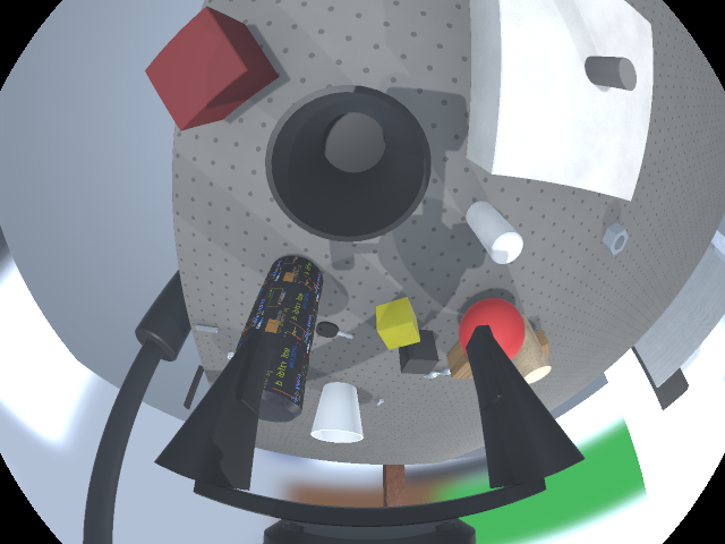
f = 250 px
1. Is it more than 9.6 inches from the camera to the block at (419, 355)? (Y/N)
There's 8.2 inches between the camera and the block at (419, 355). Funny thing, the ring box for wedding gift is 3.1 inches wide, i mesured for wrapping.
N
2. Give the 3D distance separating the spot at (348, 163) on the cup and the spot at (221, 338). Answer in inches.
9.3 inches
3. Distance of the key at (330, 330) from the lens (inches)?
The camera is 9 inches from the key at (330, 330).
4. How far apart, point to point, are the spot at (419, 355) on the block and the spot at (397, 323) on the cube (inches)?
Straight line: 1.8 inches.
